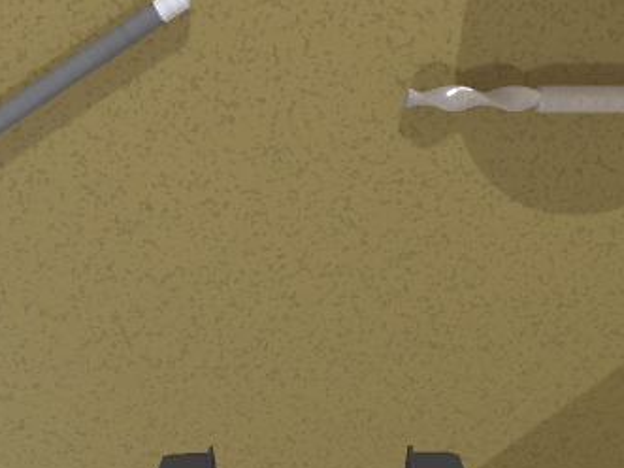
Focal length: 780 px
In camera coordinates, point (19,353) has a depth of 12 inches.
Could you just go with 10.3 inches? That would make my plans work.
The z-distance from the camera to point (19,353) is 12 inches.
